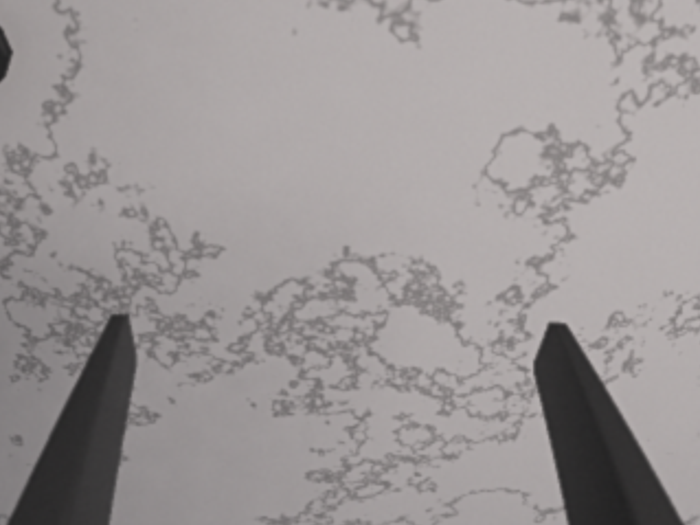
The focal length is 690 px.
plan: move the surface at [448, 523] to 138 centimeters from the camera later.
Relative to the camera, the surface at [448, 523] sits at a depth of 29 centimeters.
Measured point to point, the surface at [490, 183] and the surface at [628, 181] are 4 centimeters apart.
